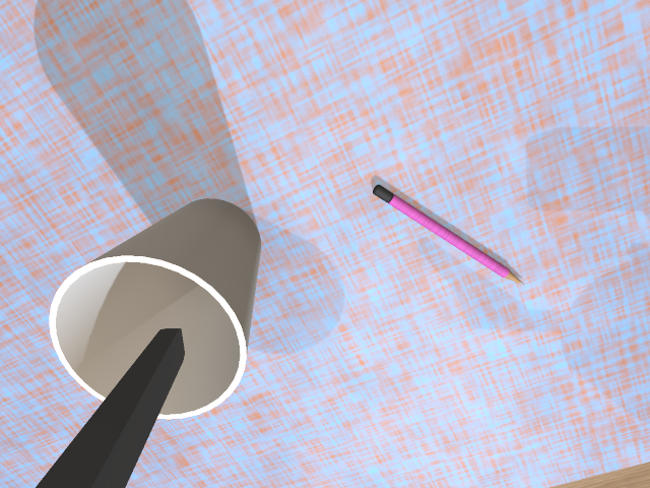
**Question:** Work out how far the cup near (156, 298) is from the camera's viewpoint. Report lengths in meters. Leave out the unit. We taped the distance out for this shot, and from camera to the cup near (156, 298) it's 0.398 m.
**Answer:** 0.398

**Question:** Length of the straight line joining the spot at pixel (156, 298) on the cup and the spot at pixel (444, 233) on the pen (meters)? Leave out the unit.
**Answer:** 0.26

